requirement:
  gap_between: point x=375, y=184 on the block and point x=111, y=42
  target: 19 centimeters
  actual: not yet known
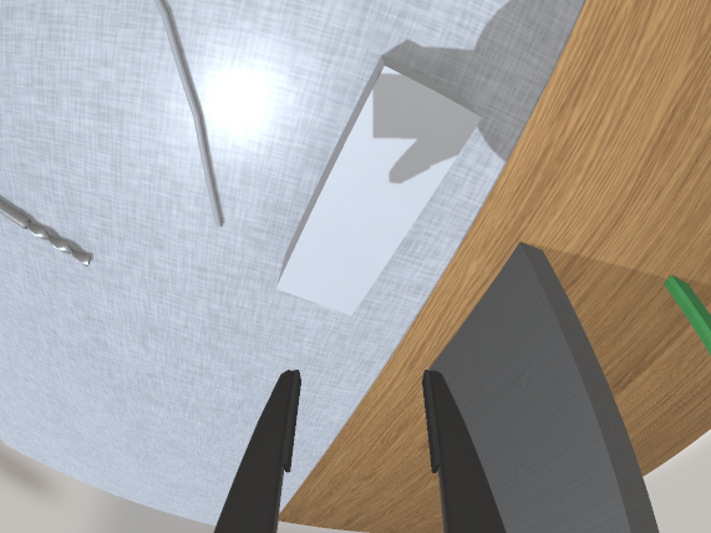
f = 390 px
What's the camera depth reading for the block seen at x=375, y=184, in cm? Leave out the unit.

15.5

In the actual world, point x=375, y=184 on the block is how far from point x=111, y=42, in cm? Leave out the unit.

14.3

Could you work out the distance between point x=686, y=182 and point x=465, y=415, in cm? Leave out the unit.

122

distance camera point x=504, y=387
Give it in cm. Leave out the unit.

113.7

